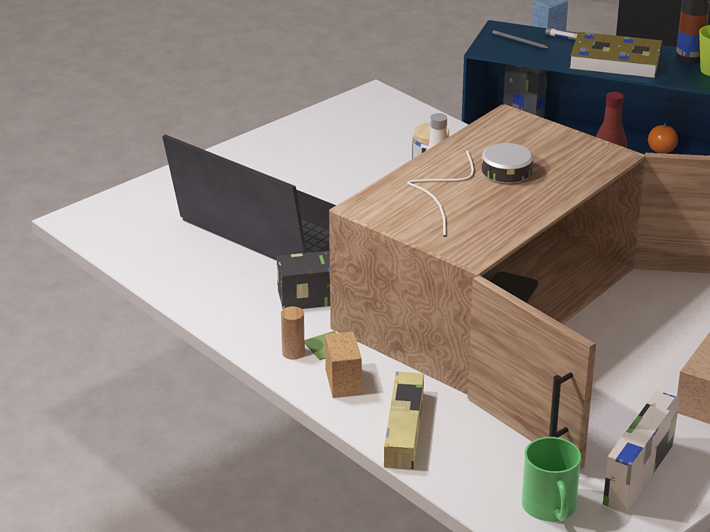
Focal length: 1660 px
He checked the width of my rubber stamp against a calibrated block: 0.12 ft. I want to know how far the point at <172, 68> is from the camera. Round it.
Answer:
18 ft
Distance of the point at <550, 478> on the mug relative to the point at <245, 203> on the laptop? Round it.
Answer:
3 ft
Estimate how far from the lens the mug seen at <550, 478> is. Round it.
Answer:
8 ft
